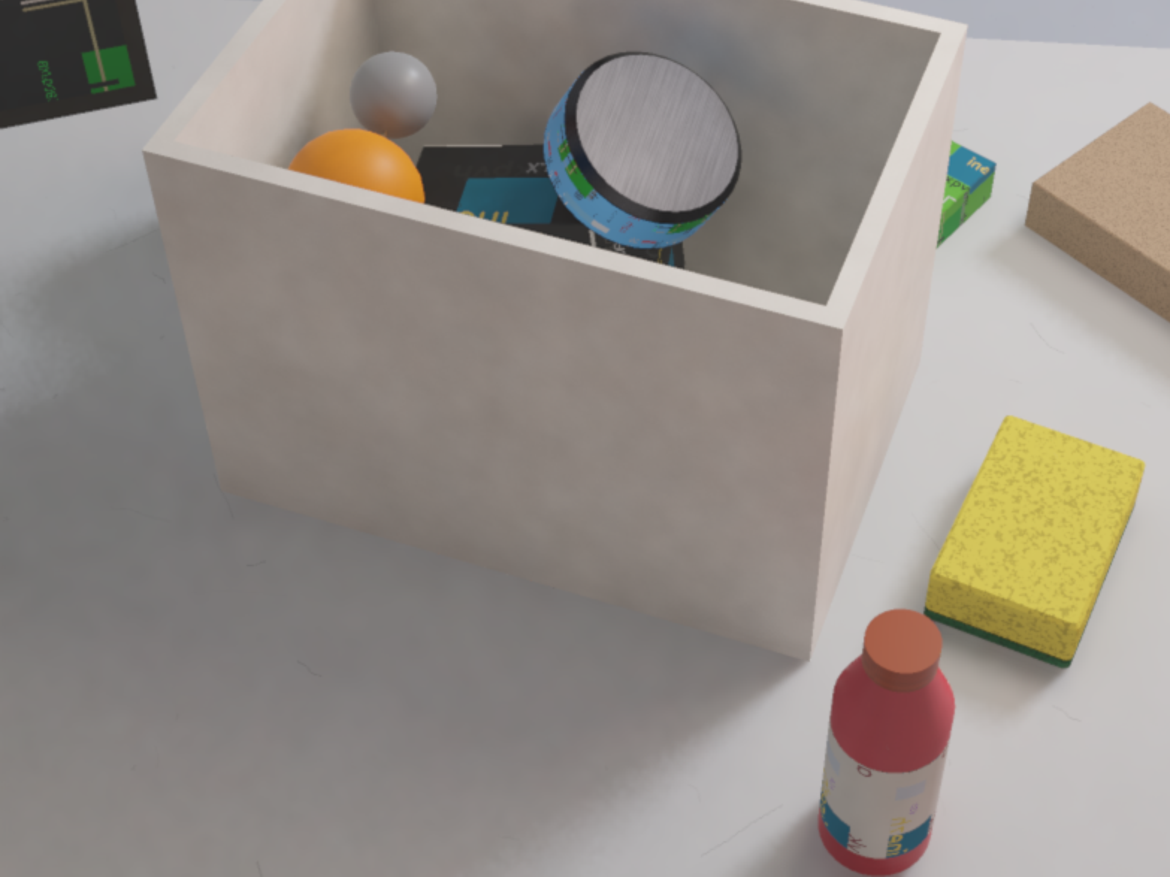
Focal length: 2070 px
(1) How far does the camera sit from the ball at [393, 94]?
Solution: approx. 93.2 centimeters
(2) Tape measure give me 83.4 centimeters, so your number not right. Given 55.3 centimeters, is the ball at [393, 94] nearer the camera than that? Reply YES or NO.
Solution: NO
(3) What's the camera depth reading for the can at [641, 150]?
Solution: approx. 80.7 centimeters
